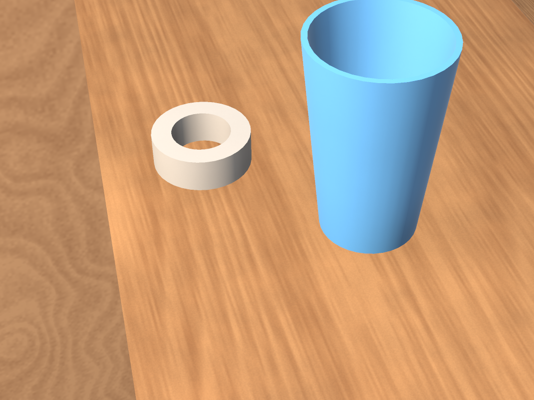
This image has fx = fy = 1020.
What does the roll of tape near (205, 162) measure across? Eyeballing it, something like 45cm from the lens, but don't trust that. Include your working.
Distance ≈ 53.9 cm
Opposite edges: (152, 147), (250, 144)
Size in pixels = √((250 − 152)² + (147 − 144)²) = 98 px
True size = distance × size in pixels ÷ focal length = 53.9 × 98 ÷ 1020 = 5.2 cm
